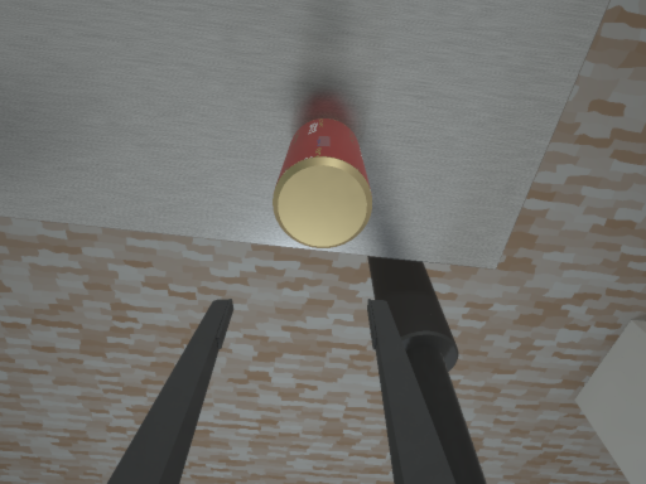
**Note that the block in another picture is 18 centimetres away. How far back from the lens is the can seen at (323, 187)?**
roughly 23.2 centimetres

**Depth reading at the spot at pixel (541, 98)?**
roughly 31.8 centimetres

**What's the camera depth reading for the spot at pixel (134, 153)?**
roughly 34.7 centimetres

